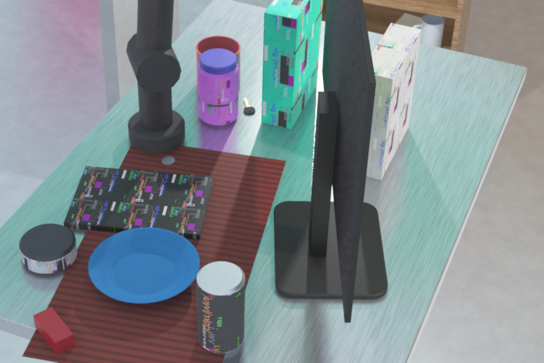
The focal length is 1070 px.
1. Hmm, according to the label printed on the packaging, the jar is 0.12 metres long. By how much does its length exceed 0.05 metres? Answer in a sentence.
That comes to 0.07 metres.
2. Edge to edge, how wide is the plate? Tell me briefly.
0.15 metres
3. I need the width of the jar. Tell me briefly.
0.06 metres wide.
